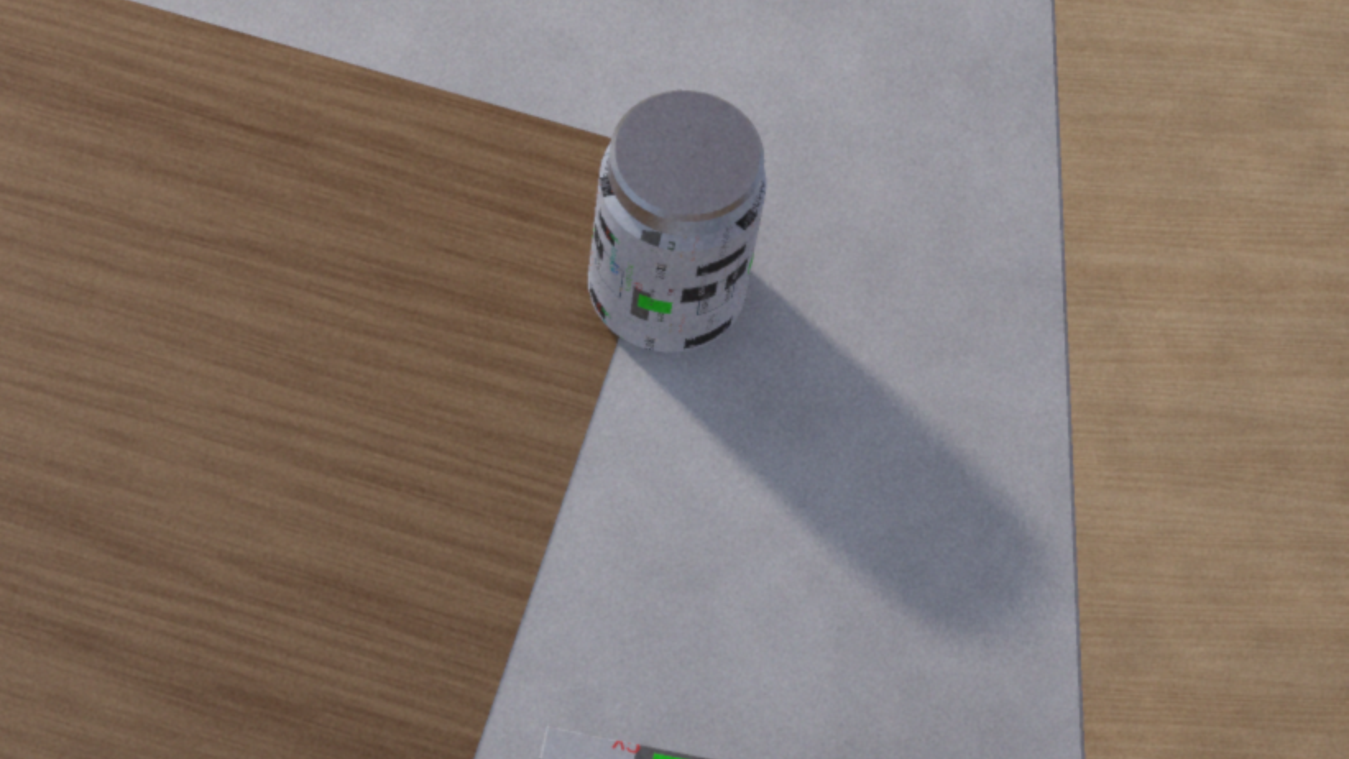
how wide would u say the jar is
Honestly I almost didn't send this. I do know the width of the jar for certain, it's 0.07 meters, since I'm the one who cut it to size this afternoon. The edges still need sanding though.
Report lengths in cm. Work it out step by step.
Actual size = 7.0 cm (as stated)
No estimate is needed, so the answer is 7.0 cm.
